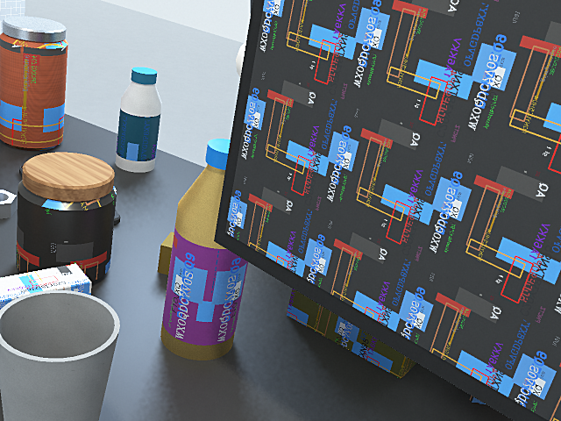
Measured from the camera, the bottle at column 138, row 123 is 82.7 centimeters away.
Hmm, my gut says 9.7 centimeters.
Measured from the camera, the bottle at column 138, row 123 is 82.7 centimeters away.
